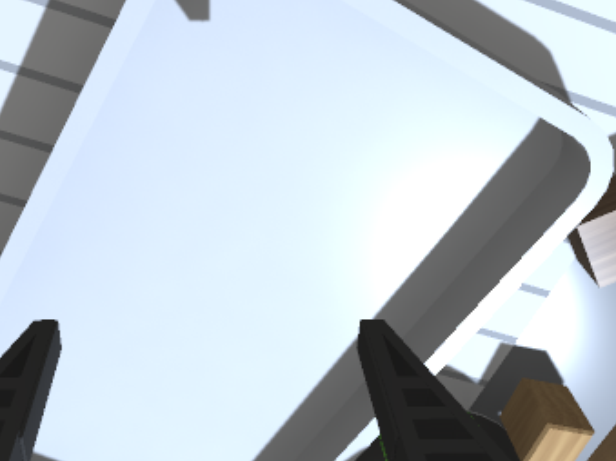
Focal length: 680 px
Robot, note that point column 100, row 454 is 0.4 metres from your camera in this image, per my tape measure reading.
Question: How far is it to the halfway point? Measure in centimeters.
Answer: 20 cm

